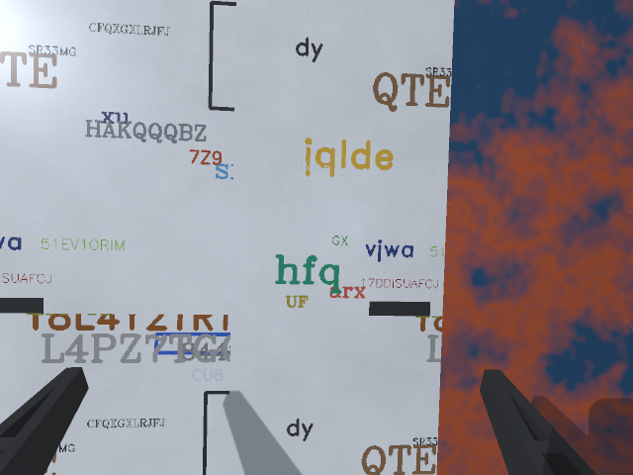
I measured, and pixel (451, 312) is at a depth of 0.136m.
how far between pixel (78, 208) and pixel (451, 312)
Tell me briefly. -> Straight line: 0.112m.
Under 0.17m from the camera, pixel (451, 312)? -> Yes.
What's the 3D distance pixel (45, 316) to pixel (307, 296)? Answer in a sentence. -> I get 0.074m.
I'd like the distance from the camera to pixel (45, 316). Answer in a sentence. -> The depth is 0.126m.
